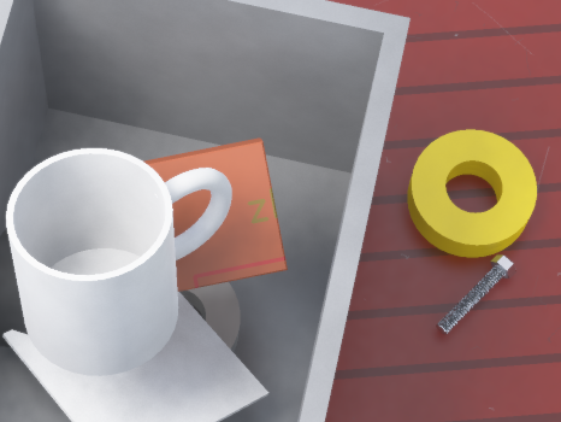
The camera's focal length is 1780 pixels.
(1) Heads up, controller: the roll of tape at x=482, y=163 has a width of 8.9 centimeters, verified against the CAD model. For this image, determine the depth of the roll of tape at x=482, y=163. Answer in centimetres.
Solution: 128.7 centimeters
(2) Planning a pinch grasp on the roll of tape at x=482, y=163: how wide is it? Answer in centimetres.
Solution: 8.9 centimeters
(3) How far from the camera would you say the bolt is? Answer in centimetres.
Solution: 126.4 centimeters
